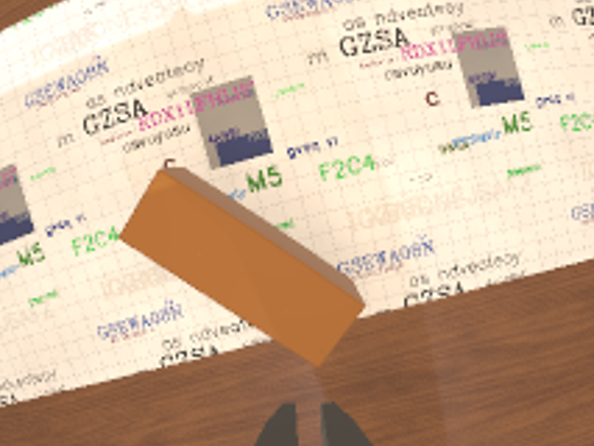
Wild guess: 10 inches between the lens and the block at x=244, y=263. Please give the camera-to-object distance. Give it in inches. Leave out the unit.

11

